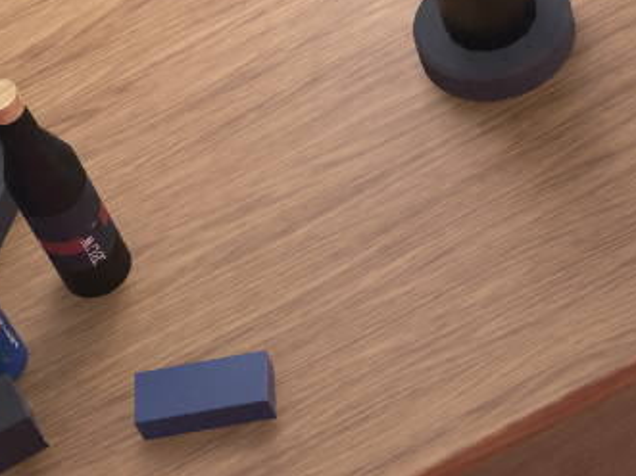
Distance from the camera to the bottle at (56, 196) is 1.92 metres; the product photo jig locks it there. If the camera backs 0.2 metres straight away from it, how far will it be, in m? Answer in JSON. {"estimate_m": 2.12}
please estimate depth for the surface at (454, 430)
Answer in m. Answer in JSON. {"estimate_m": 1.87}
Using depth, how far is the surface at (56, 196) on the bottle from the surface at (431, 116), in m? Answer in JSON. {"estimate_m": 0.38}
